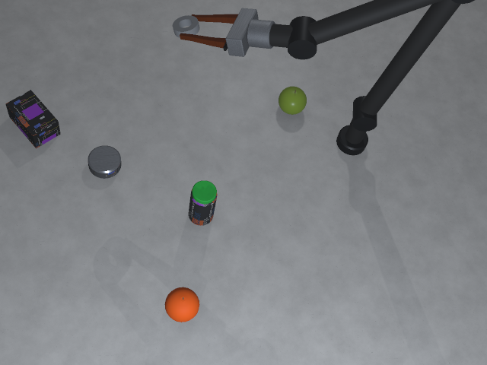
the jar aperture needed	6 cm
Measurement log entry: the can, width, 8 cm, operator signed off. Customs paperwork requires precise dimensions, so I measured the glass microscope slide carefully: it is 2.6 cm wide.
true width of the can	8 cm
